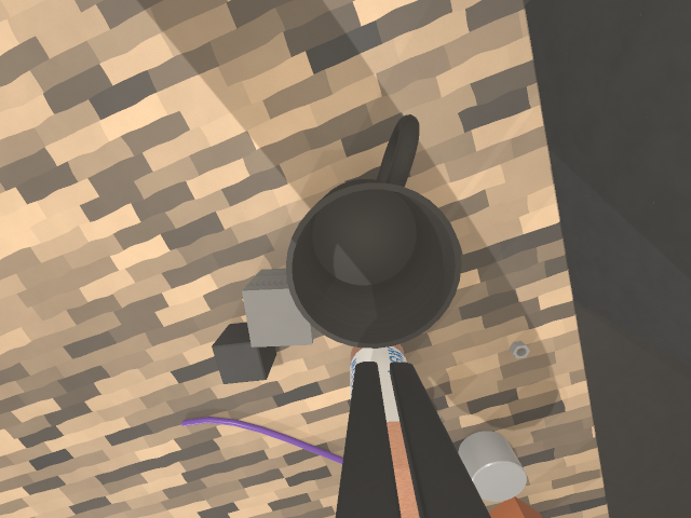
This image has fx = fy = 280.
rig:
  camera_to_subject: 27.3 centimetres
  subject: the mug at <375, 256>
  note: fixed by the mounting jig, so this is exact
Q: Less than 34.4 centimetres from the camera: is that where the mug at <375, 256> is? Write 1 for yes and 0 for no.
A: 1
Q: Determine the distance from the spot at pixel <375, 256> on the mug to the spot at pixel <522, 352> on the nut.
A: 19.4 centimetres.
